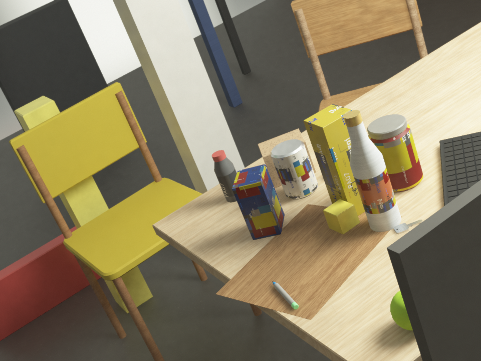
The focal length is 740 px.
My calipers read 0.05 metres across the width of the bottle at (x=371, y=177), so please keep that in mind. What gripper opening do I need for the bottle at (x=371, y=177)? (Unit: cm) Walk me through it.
True span = 5.0 cm, as given
So the width is 5.0 cm.
